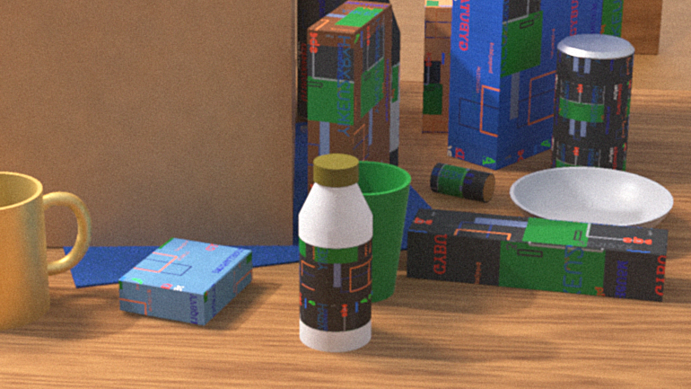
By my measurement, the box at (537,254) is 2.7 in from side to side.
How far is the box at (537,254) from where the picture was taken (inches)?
Around 54.4 in.

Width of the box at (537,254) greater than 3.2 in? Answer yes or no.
No.

